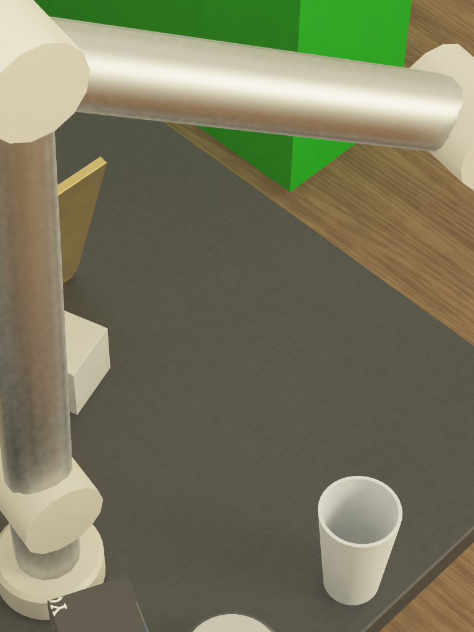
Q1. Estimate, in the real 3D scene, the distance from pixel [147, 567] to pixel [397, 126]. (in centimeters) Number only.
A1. 48.8

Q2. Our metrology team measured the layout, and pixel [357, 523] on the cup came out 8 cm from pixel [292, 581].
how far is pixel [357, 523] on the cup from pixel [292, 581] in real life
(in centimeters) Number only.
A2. 8

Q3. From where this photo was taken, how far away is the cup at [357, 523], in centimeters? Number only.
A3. 145.2

